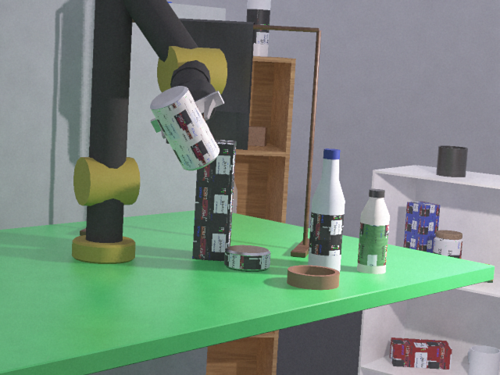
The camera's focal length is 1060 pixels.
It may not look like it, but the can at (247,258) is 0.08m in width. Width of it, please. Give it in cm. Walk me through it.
Physical span = 8.0 cm, as given
So the width is 8.0 cm.
